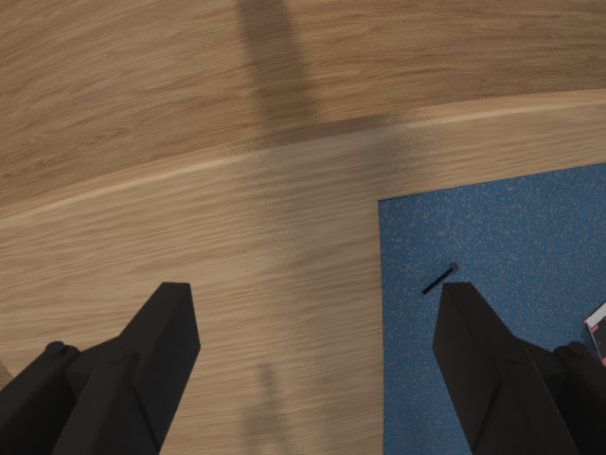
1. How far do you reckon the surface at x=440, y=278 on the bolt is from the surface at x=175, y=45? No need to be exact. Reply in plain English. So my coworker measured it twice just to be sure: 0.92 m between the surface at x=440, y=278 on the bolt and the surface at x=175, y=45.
I get 0.92 m.
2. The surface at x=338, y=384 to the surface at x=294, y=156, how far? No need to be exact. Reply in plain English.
It comes to 0.16 m.
